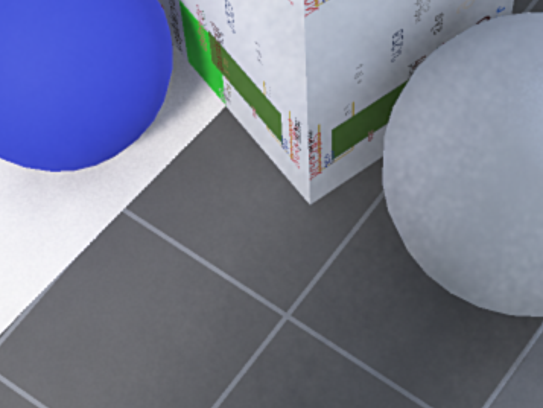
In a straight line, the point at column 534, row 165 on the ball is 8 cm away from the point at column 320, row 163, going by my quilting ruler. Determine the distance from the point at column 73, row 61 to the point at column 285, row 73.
about 5 cm
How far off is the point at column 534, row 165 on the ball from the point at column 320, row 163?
8 cm
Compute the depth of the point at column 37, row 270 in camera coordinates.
about 46 cm
